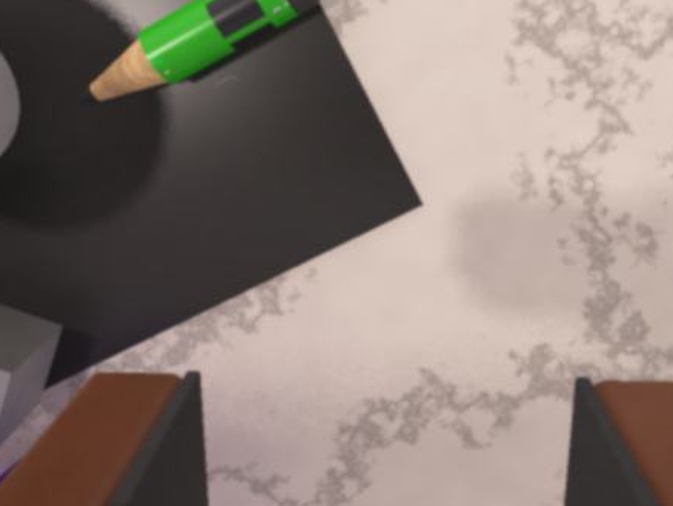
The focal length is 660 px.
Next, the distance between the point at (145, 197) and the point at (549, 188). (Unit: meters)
roughly 0.14 metres
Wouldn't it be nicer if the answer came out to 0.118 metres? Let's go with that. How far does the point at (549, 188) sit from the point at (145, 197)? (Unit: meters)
roughly 0.14 metres
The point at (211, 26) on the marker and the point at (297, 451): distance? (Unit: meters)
roughly 0.161 metres
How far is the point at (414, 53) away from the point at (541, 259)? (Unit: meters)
roughly 0.085 metres
